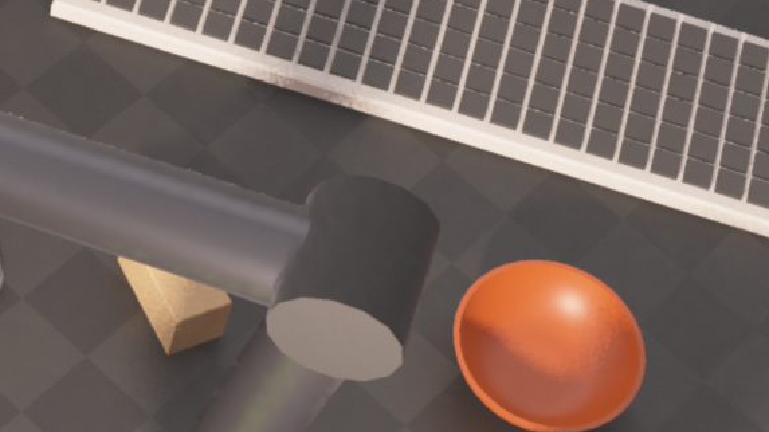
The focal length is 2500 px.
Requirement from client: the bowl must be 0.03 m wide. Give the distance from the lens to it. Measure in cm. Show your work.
Real size ≈ 10.3 cm
Edge pixels: (479, 278), (616, 414)
Size in pixels = √((616 − 479)² + (414 − 278)²) = 193 px
Distance = focal length × real size / size in pixels = 2500 × 10.3 / 193 = 133.4 cm
